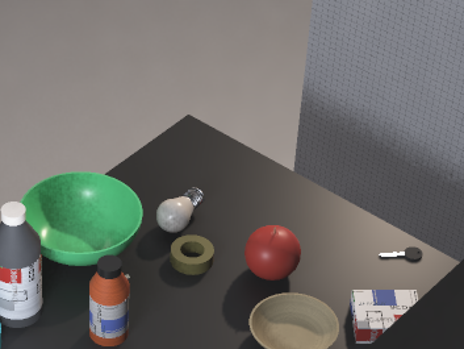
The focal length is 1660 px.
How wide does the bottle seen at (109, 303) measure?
0.05 metres.
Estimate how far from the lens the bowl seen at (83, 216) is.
2.25 metres.
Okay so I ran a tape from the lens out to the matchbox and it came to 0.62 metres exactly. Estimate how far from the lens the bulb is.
2.21 metres.
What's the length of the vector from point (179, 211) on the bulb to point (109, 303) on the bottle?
0.23 metres.
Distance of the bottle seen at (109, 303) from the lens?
2.03 metres.
